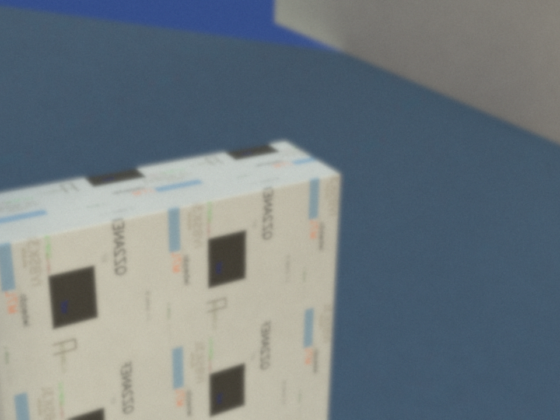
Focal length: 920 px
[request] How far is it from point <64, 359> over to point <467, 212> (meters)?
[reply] 2.731 metres
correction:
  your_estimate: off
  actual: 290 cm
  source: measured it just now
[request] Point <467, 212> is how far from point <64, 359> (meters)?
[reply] 2.9 metres
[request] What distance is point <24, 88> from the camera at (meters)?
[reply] 4.48 metres
